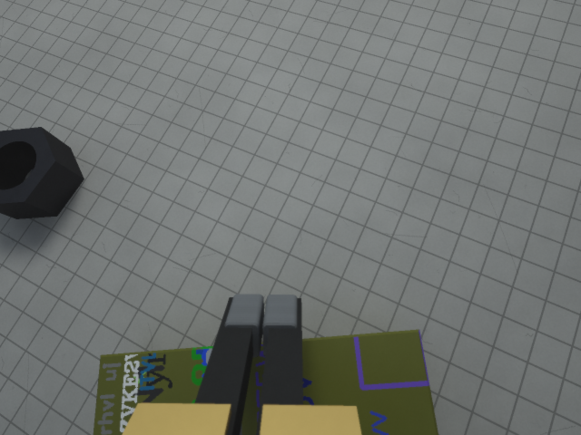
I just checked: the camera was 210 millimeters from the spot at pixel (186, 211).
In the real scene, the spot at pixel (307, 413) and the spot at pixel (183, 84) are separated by 215 millimeters, point to point.
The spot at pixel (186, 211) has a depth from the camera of 210 millimeters.
